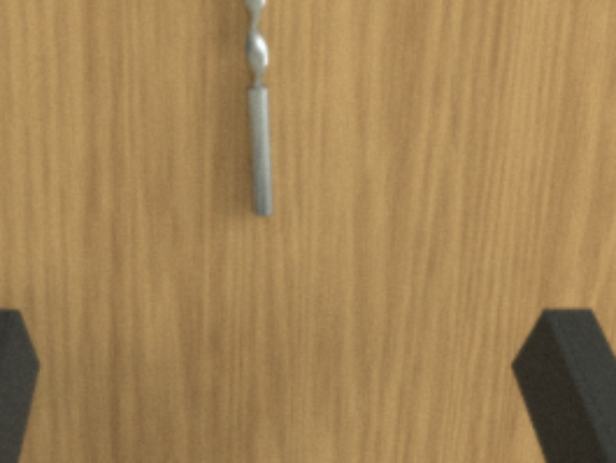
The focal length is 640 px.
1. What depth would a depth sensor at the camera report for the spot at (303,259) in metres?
0.146 metres
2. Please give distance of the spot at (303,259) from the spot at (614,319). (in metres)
0.088 metres
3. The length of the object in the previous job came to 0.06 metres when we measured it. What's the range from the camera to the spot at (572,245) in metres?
0.17 metres
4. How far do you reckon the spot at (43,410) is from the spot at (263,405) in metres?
0.05 metres
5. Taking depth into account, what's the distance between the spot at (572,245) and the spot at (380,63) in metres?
0.07 metres
